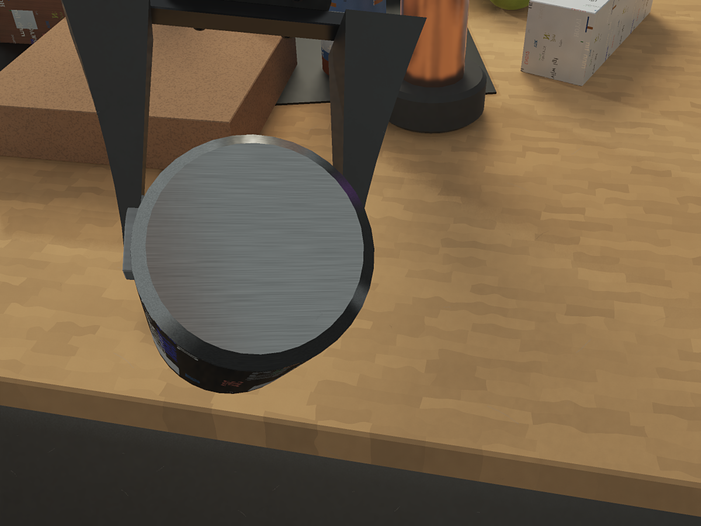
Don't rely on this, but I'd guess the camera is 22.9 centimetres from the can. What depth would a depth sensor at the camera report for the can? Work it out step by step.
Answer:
Real size ≈ 6.5 cm
Edge pixels: (139, 296), (368, 220)
Apparent size = sqrt((368 - 139)^2 + (296 - 220)^2) = 241 px
Focal length ≈ 760 px
Depth = focal length * real size / apparent size = 760 * 6.5 / 241 = 20.5 cm
